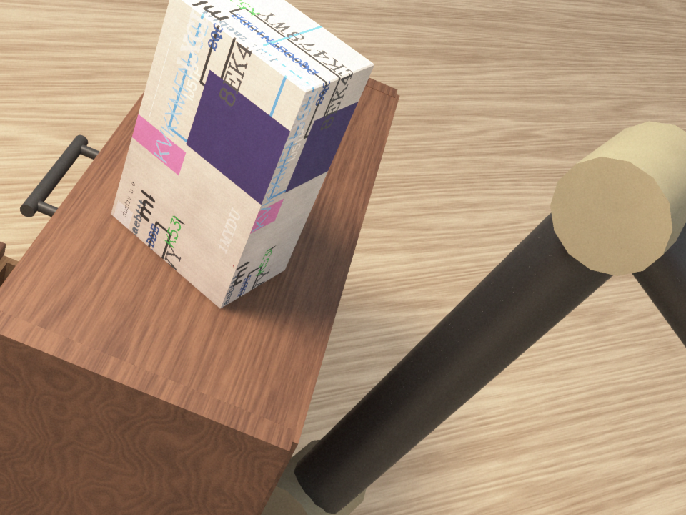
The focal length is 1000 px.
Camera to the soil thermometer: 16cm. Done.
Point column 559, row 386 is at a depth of 137.8cm.
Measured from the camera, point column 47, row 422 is 57.3cm away.
